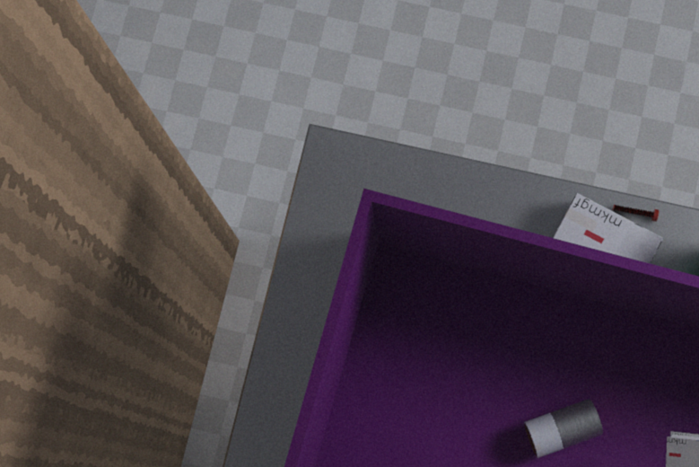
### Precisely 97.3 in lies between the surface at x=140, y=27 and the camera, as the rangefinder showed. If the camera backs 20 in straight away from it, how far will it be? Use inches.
117.3

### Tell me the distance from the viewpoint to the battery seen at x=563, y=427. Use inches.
52

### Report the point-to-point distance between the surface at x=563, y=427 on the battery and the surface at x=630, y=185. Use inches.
44

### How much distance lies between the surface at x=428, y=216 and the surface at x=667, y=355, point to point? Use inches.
13.1

